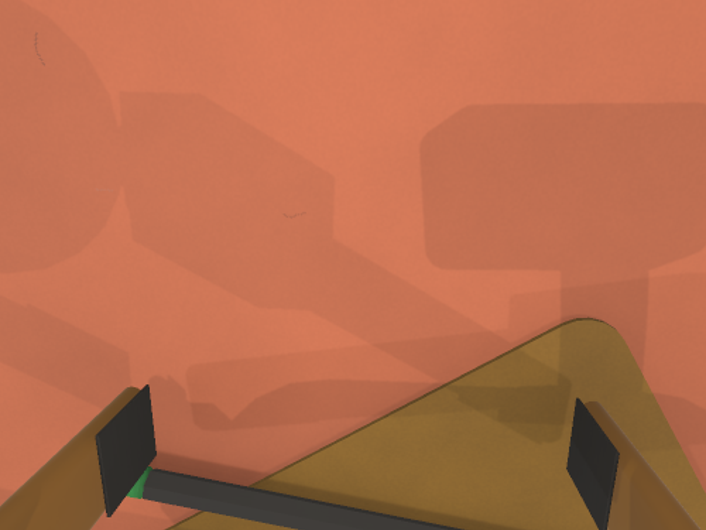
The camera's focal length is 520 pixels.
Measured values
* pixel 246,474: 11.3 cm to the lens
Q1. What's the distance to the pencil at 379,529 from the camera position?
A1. ~10.6 cm

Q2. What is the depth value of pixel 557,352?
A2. ~9.8 cm

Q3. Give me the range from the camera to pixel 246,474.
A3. 11.3 cm

